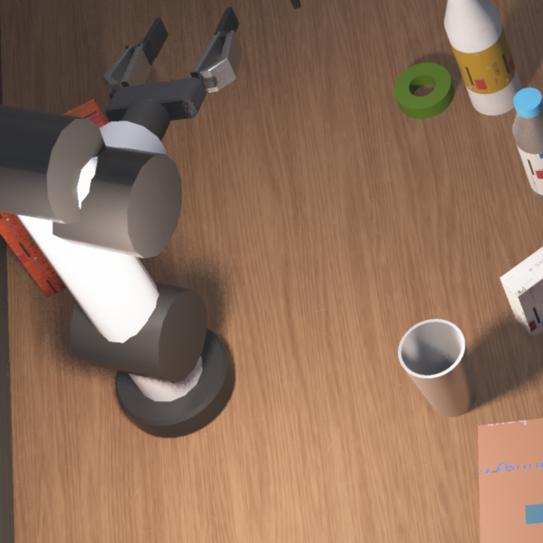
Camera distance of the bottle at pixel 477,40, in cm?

213

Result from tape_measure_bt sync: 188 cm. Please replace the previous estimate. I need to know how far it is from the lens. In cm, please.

188

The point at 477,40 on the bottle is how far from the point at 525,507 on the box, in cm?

47

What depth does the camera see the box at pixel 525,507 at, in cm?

169

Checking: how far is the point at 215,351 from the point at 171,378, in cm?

10

